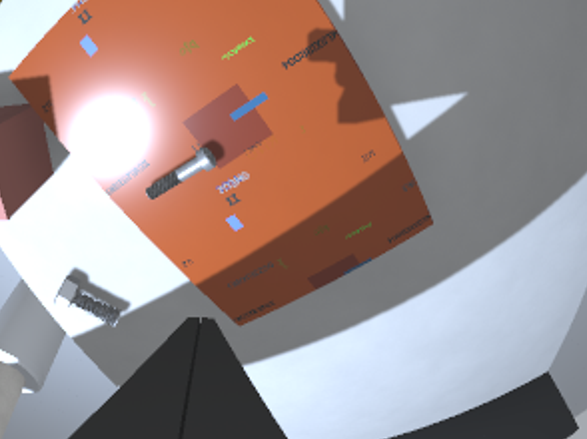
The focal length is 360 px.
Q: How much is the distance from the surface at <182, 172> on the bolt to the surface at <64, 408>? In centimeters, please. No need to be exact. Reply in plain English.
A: The distance from the surface at <182, 172> on the bolt to the surface at <64, 408> is 201 centimetres.
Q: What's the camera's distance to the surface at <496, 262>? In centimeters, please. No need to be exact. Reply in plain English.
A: The distance between the lens and the surface at <496, 262> is 28 centimetres.
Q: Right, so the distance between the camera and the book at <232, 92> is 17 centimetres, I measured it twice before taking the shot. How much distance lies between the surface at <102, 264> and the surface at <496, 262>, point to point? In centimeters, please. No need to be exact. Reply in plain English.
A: The surface at <102, 264> and the surface at <496, 262> are 32 centimetres apart.
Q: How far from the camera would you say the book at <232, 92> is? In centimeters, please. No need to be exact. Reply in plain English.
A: The camera sees the book at <232, 92> at a depth of 17 centimetres.
